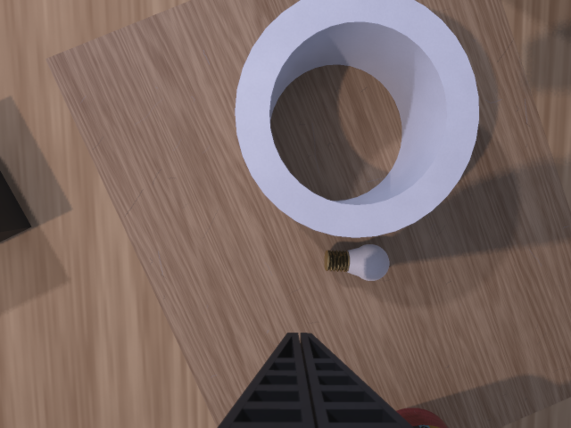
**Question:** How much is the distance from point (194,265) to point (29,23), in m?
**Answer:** 0.155

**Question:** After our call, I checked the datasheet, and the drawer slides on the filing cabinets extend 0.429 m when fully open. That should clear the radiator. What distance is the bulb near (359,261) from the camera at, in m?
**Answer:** 0.177

